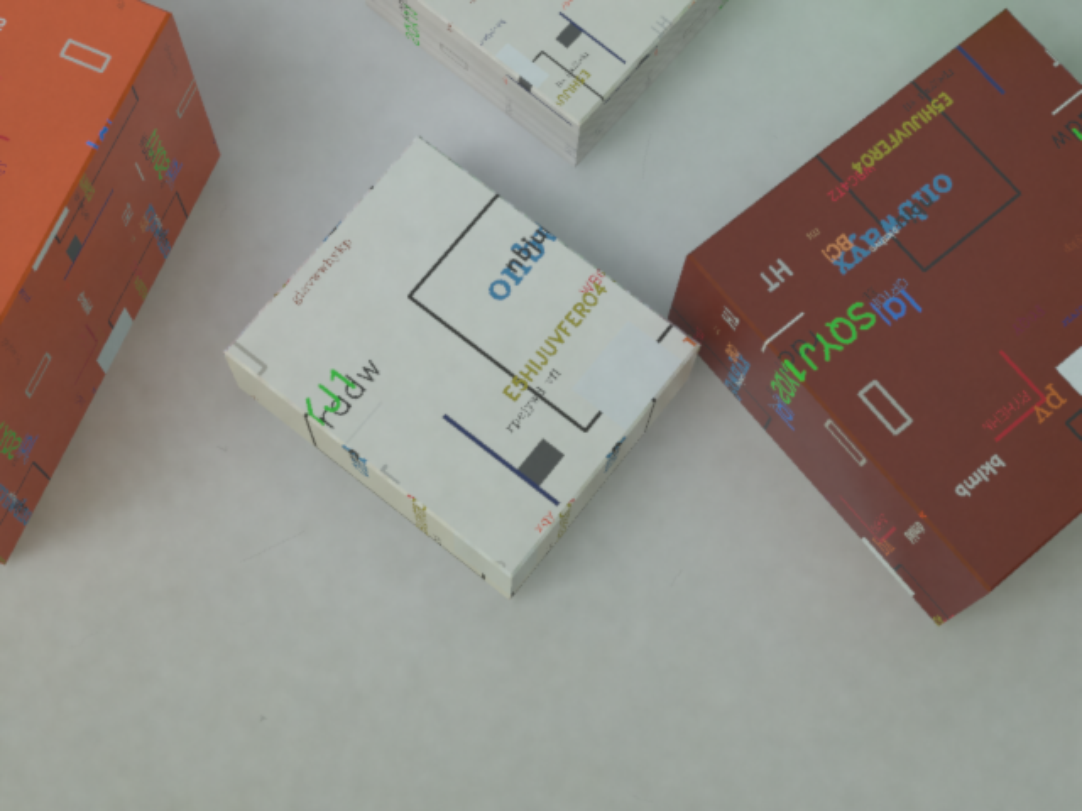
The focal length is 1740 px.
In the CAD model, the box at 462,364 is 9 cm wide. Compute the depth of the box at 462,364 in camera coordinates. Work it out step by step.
Physical size ≈ 9.0 cm, as given
Endpoints: (318, 246), (609, 475)
Size in the image = sqrt((609 - 318)^2 + (475 - 246)^2) = 370 px
Depth = focal length * physical size / size in the image = 1740 * 9.0 / 370 = 42.3 cm
